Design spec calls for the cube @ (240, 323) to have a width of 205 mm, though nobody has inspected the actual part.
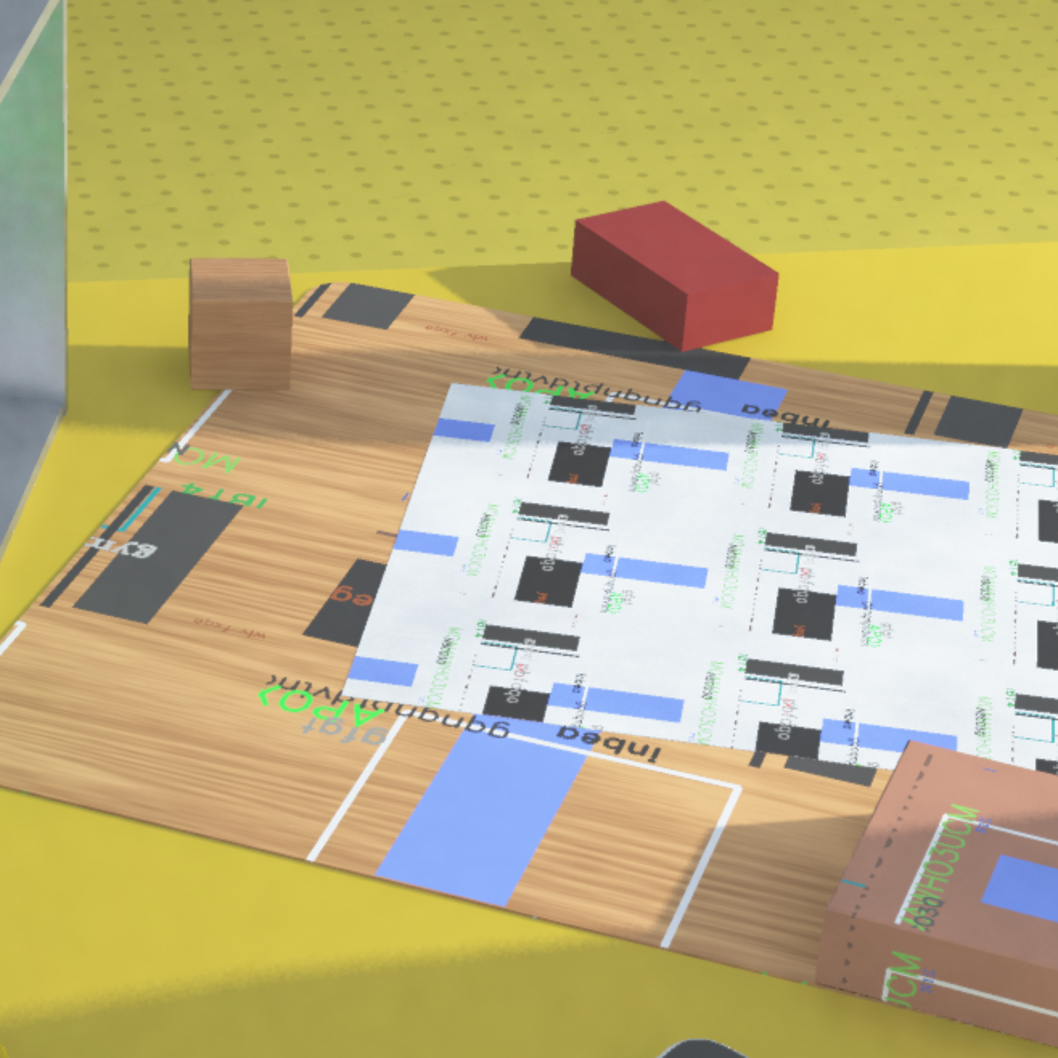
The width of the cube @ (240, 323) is 35 mm.
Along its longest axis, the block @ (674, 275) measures 80 mm.
